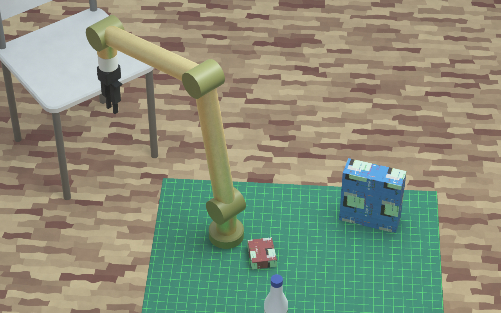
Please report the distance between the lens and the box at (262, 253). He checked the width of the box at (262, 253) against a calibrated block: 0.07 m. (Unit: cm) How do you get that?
True size ≈ 7.0 cm (from the question)
Edges: (249, 254), (274, 251)
Size in the image = sqrt((274 - 249)^2 + (254 - 251)^2) = 25 px
Focal length ≈ 1280 px
Depth = focal length * true size / size in the image = 1280 * 7.0 / 25 = 358.4 cm
